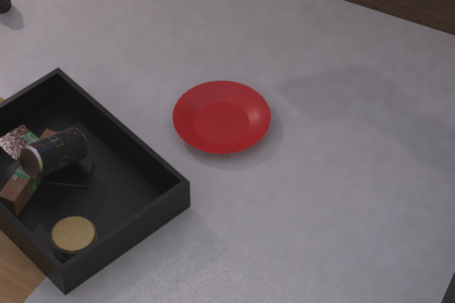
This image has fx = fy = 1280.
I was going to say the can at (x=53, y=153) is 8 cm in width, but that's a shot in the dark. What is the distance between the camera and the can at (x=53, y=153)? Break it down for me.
Physical size ≈ 6.5 cm
Edges: (47, 136), (60, 168)
Size in the image = sqrt((60 - 47)^2 + (168 - 136)^2) = 35 px
Depth = focal length * physical size / size in the image = 1280 * 6.5 / 35 = 237.7 cm
